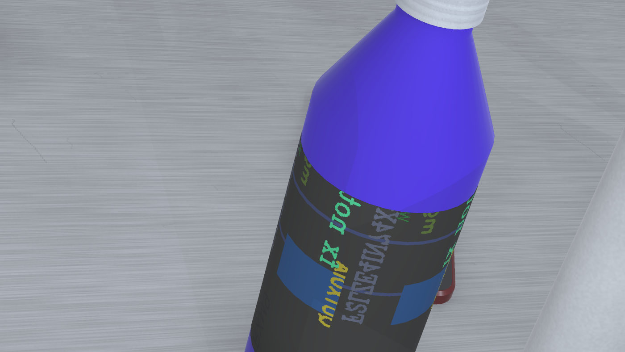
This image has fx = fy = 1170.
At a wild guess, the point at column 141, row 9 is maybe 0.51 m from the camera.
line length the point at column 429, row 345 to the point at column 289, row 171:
0.13 m
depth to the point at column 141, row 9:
0.68 m
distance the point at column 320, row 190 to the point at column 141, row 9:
0.32 m
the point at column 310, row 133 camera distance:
0.4 m
